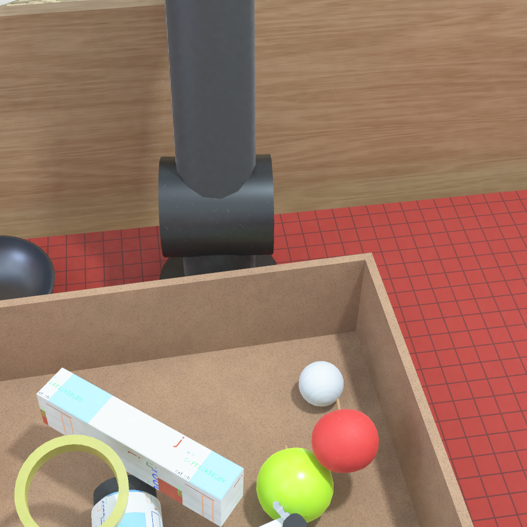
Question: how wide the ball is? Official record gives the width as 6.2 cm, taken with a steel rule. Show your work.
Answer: Real size = 6.2 cm (as stated)
No estimate is needed, so the answer is 6.2 cm.
